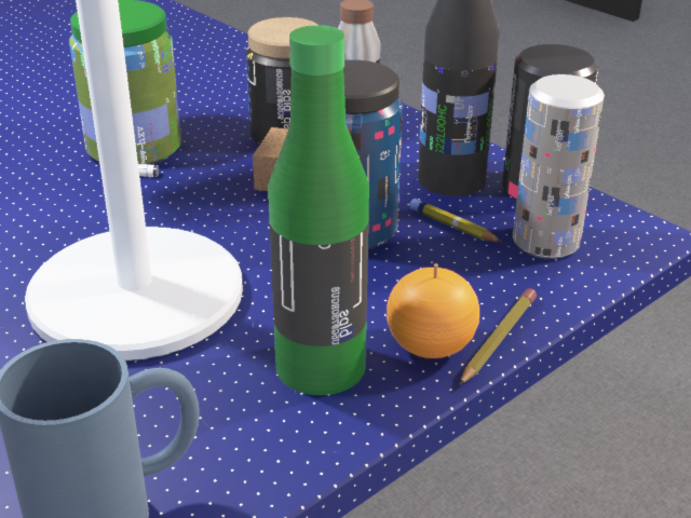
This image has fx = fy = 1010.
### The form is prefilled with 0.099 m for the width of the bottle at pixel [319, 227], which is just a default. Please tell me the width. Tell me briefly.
0.058 m, roughly.

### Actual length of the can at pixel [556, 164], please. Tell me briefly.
0.139 m, roughly.

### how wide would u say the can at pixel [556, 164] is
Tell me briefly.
0.051 m wide.

